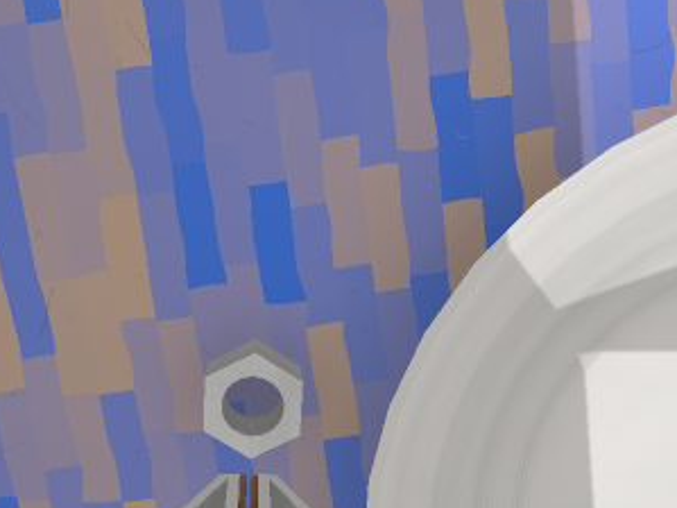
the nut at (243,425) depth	22 centimetres
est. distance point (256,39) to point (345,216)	5 centimetres
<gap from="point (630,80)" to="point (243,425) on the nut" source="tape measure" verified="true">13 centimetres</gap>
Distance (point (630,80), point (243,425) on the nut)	13 centimetres
